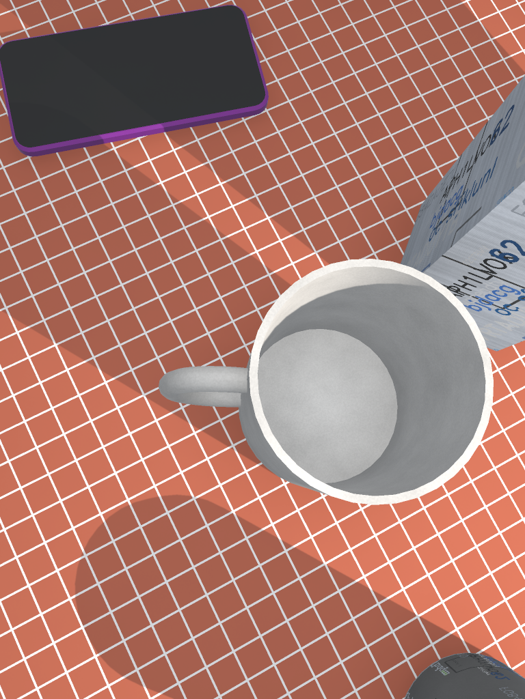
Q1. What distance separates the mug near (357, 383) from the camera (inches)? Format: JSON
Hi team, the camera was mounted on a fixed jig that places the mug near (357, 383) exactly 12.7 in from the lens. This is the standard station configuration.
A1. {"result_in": 12.7}

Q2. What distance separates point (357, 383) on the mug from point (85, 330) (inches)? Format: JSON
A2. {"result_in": 6}

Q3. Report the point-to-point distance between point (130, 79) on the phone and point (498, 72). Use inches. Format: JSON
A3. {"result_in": 8.9}

